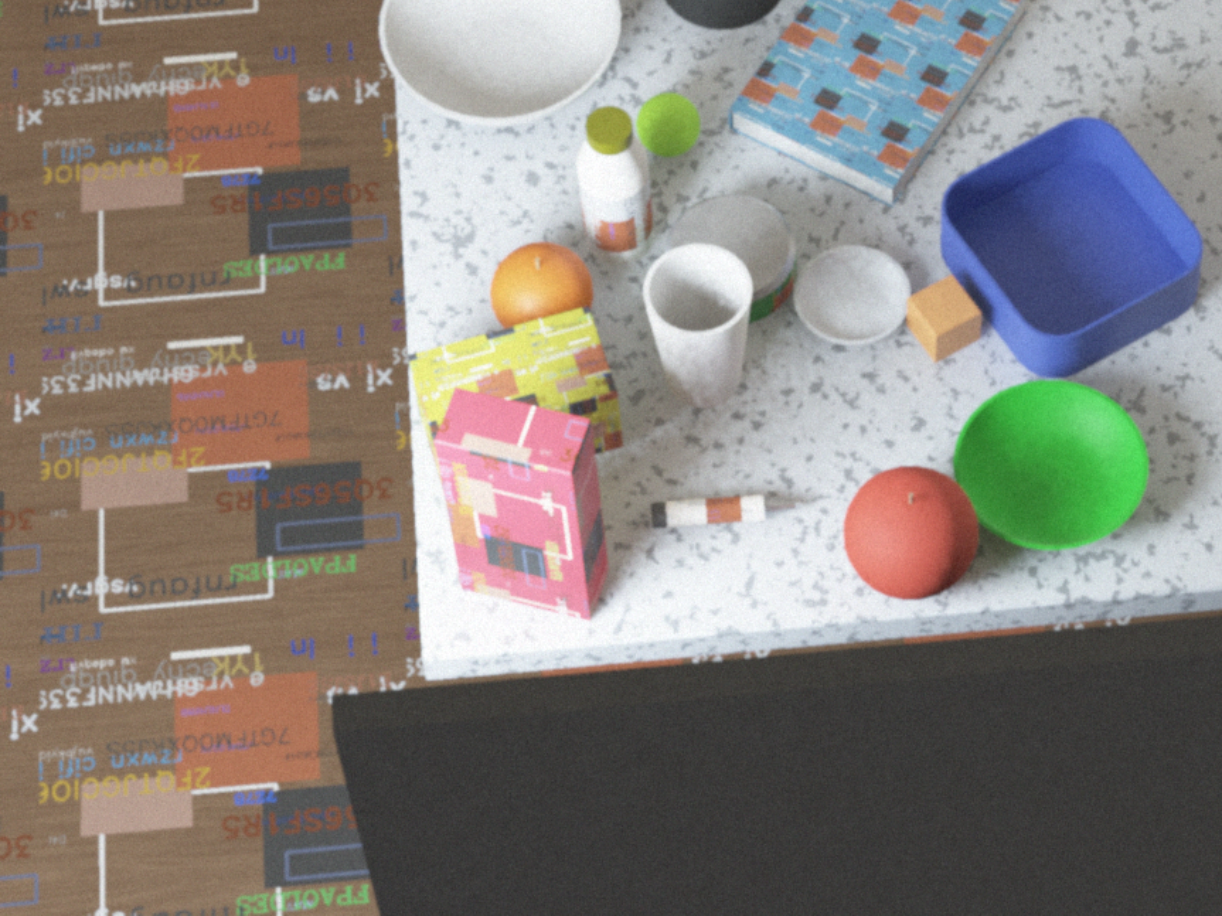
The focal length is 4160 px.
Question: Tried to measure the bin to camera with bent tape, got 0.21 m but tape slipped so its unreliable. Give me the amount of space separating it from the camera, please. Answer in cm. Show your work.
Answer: Real span ≈ 14.7 cm
Edge pixels: (973, 300), (1166, 193)
Span in the image = √((1166 − 973)² + (300 − 193)²) = 221 px
Distance = focal length × real span ÷ span in the image = 4160 × 14.7 ÷ 221 = 276.7 cm
